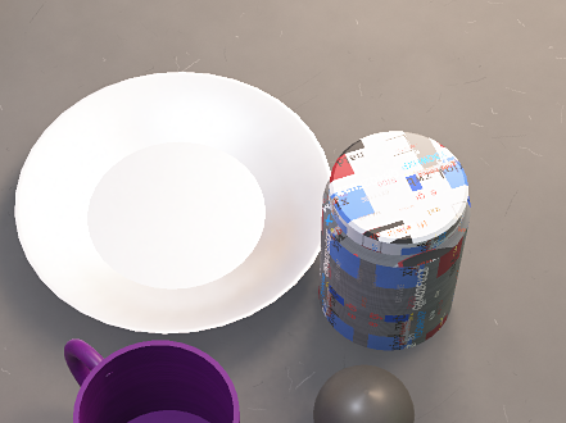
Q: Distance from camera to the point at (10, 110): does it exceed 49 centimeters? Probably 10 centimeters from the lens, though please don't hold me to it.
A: yes
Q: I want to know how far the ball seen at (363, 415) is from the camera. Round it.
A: 75 centimeters
